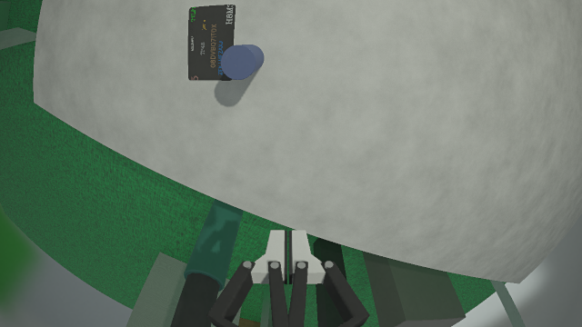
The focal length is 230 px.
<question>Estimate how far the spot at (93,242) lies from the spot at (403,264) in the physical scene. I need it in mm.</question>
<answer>Straight line: 2899 mm.</answer>
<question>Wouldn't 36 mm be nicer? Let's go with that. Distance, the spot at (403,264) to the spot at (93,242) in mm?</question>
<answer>~2899 mm</answer>
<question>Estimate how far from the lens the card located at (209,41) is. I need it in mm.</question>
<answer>That's 215 mm.</answer>
